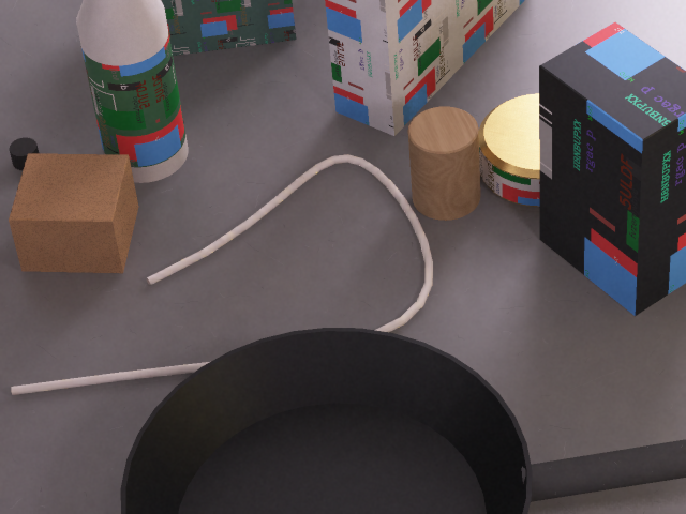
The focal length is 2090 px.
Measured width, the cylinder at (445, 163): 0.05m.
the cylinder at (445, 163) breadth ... 0.05m
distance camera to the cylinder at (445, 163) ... 1.53m
